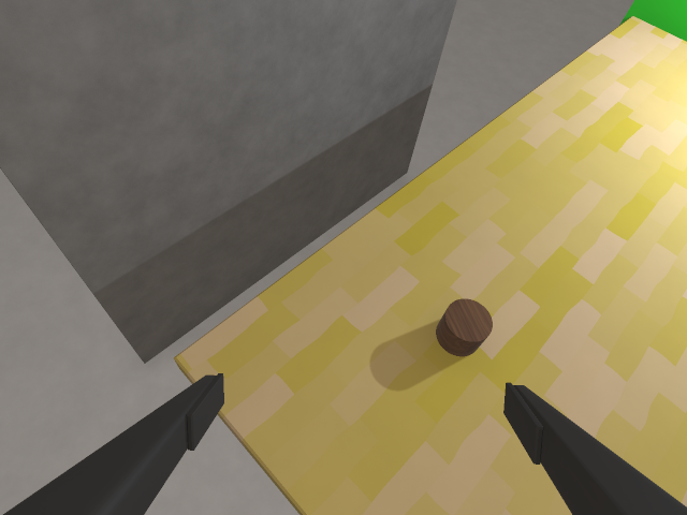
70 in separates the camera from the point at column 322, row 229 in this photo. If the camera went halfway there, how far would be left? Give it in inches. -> 35 in
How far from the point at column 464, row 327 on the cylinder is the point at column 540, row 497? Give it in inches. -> 7.5 in
